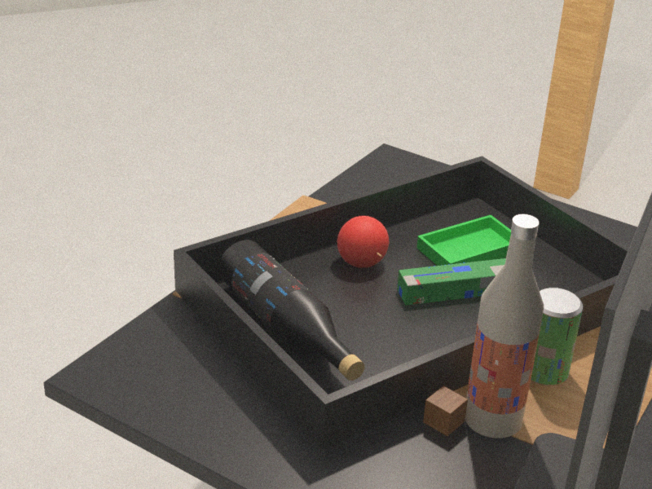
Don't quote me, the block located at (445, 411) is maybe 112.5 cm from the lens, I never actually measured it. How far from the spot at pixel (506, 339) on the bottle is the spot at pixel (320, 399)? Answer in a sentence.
Measured in 3D, the distance from the spot at pixel (506, 339) on the bottle to the spot at pixel (320, 399) is 23.6 cm.

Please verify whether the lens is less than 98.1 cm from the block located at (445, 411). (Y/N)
N

